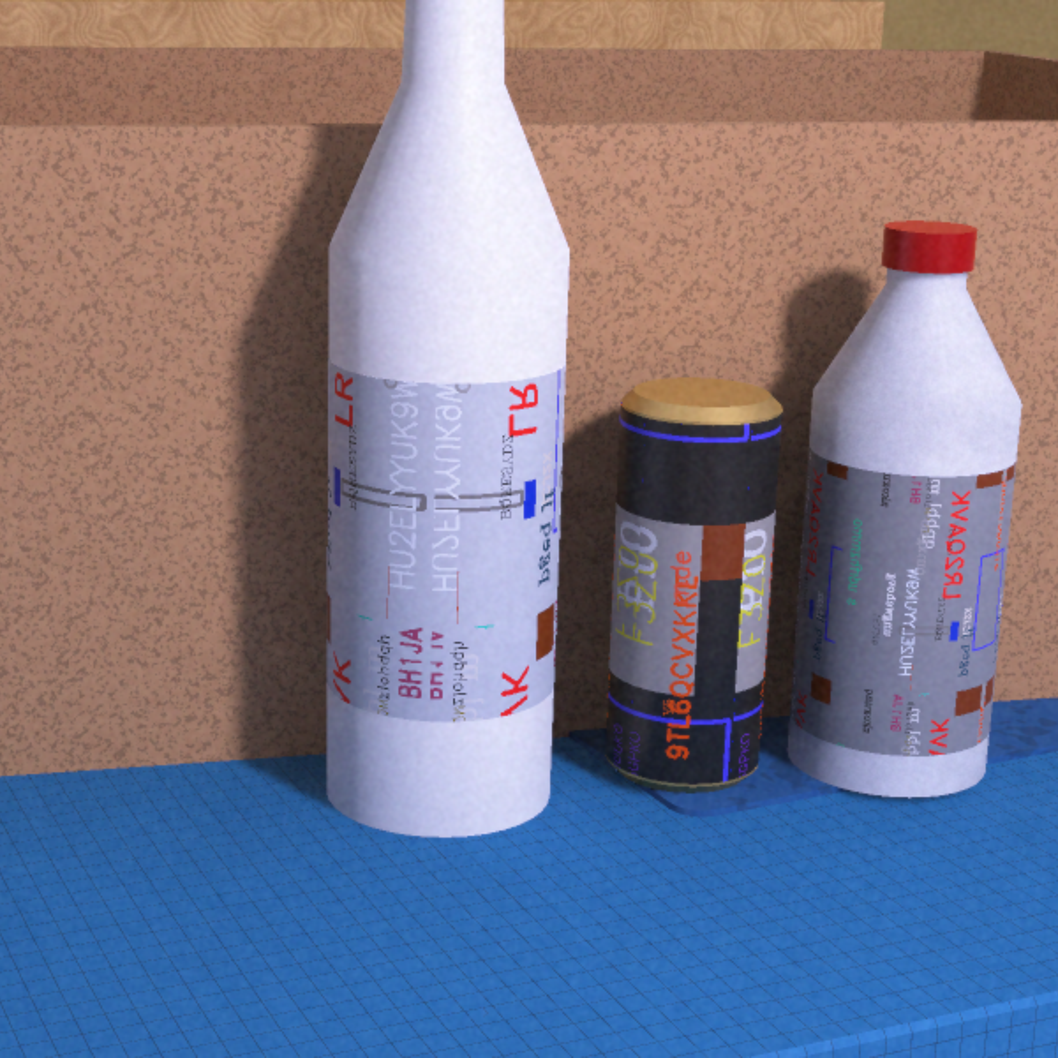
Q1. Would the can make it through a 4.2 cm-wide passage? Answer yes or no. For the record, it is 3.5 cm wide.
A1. yes

